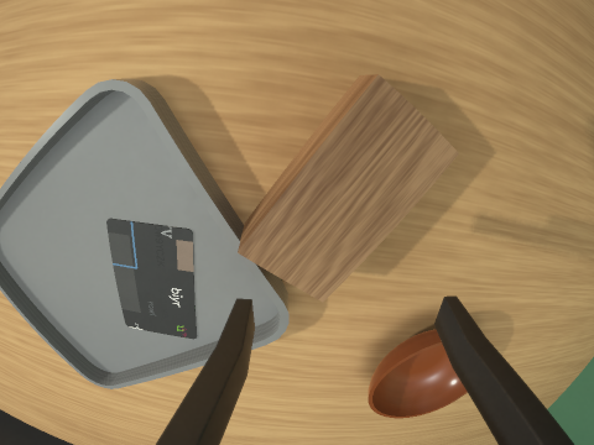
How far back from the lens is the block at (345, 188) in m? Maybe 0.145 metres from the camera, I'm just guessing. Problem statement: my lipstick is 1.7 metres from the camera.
0.126 metres

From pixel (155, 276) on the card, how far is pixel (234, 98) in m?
0.113 metres

